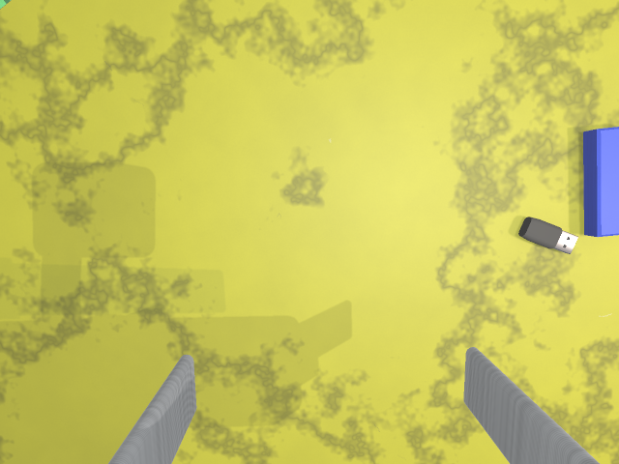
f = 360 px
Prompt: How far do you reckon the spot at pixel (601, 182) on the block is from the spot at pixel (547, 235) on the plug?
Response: 1.6 inches.

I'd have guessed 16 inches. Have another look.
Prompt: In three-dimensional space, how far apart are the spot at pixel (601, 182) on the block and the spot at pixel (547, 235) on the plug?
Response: 1.6 inches.

